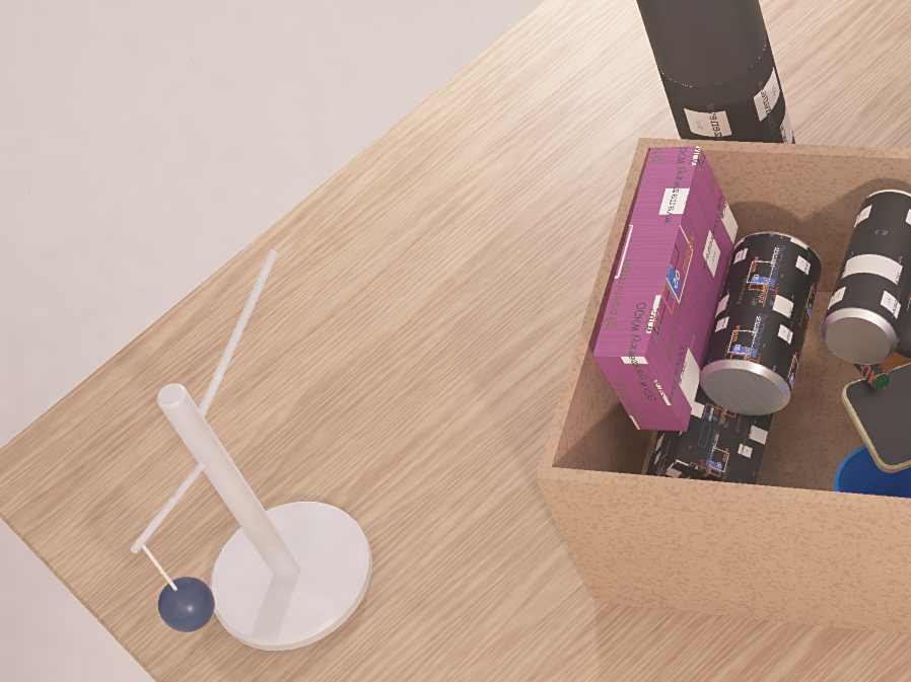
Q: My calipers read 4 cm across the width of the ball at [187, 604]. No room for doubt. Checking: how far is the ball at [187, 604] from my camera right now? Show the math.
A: Actual span = 4.0 cm, as given
Endpoints: (158, 604), (214, 604)
Span in pixels = 214 − 158 = 56 px
Focal length ≈ 2410 px
Distance from the camera = focal length × actual span / span in pixels = 2410 × 4.0 / 56 = 172.1 cm
